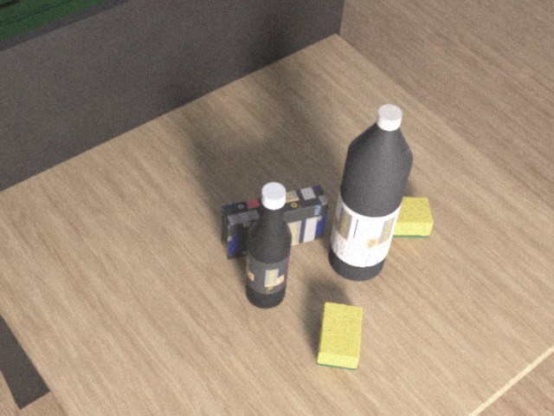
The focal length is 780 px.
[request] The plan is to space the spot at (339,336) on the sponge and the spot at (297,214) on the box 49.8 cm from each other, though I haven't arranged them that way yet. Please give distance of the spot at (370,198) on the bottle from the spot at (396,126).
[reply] Just about 10.9 cm.
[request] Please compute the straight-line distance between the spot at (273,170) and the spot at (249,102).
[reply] Straight line: 16.8 cm.
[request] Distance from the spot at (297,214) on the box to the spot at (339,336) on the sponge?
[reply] It comes to 19.5 cm.
